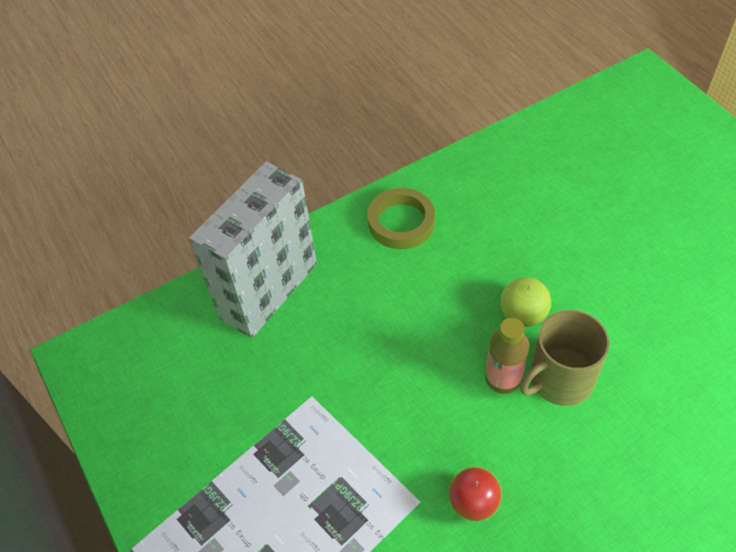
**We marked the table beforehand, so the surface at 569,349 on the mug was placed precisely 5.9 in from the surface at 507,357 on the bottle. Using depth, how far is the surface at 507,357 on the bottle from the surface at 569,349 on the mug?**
5.9 in.

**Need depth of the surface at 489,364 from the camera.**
42 in.

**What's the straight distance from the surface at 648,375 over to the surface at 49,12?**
99.6 in.

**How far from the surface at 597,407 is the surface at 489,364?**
6.4 in.

